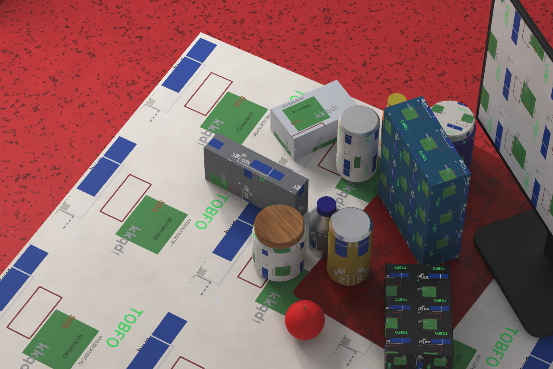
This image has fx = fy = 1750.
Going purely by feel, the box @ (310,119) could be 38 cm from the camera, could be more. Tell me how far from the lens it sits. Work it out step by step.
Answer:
Real span ~ 9.2 cm
Edge pixels: (303, 94), (326, 145)
Span in pixels = sqrt((326 - 303)**2 + (145 - 94)**2) = 56 px
Depth = focal length * real span / span in pixels = 1750 * 9.2 / 56 = 287.5 cm
